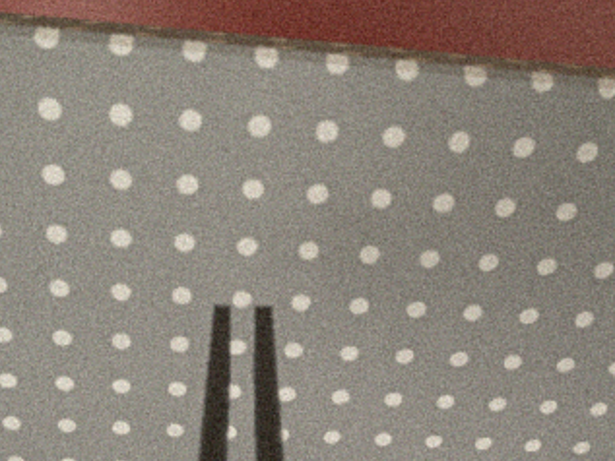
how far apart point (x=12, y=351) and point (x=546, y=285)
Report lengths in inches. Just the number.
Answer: 5.7
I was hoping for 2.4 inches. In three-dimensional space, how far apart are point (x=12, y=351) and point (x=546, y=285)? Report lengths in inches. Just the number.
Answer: 5.7
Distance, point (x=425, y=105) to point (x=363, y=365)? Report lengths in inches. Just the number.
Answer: 3
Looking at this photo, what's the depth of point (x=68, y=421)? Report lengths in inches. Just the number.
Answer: 5.9
